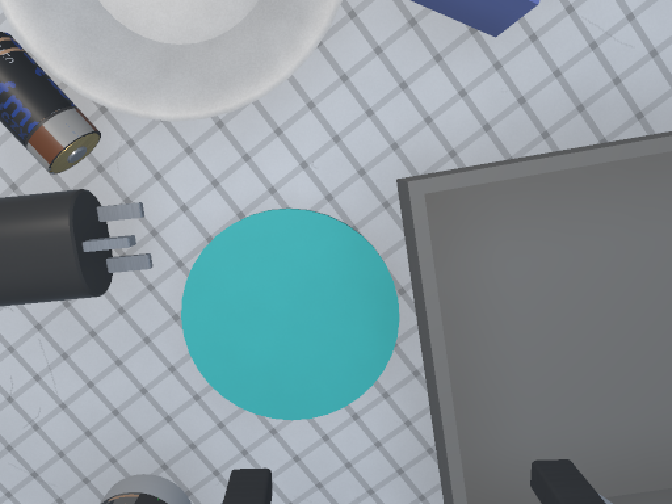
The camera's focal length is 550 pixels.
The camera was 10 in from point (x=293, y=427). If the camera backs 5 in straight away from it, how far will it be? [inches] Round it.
15 in.
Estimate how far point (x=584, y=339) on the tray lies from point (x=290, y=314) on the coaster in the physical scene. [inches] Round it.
Roughly 5 in.
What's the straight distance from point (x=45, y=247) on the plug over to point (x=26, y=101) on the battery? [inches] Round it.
Roughly 2 in.
